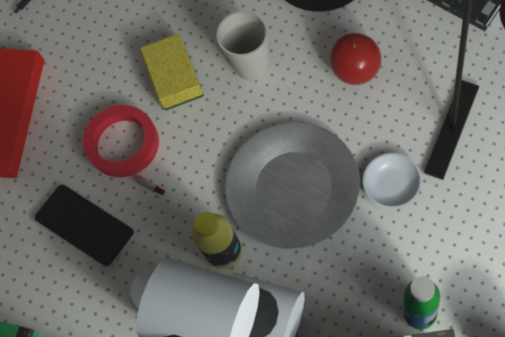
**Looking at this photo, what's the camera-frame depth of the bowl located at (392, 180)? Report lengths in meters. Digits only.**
1.371

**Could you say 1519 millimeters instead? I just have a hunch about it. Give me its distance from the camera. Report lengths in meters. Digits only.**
1.371

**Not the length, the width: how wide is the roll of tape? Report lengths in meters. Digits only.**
0.106

